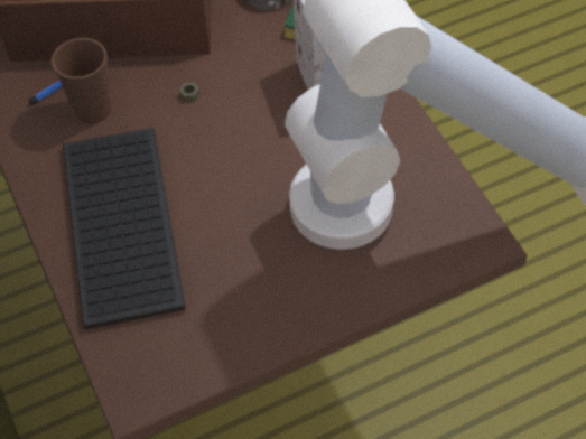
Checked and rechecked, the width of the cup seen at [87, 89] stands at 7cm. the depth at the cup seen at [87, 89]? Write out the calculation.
Real span = 7.0 cm (given)
Opposite edges: (64, 90), (107, 70)
Span in the image = √((107 - 64)² + (90 - 70)²) = 47 px
Focal length ≈ 1170 px
Depth = focal length × real span / span in the image = 1170 × 7.0 / 47 = 174.3 cm
